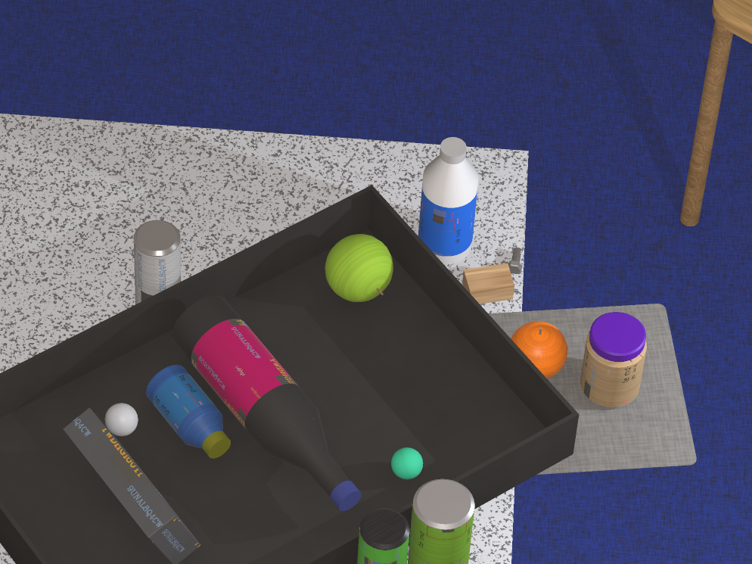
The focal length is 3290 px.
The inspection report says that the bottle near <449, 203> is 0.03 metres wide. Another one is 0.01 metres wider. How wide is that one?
0.04 metres
